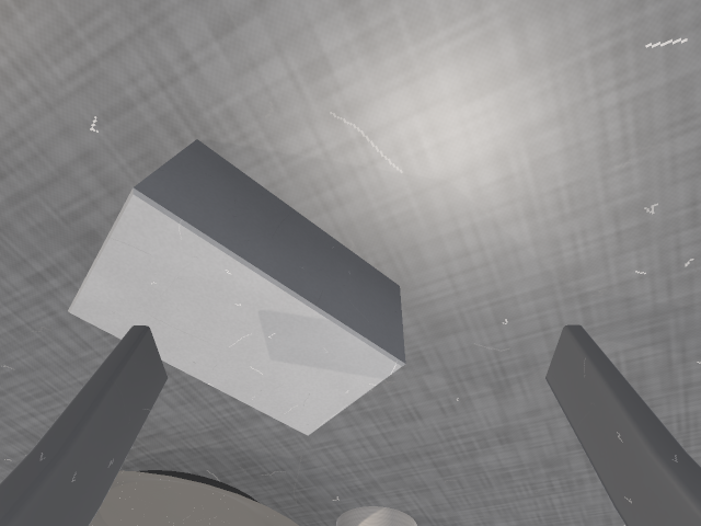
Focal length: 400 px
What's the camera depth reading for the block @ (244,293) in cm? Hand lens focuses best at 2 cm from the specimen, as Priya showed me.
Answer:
9
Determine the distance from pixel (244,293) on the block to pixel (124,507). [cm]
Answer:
22
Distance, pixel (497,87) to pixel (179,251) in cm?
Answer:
9
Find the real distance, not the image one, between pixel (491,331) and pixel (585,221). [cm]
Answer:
5
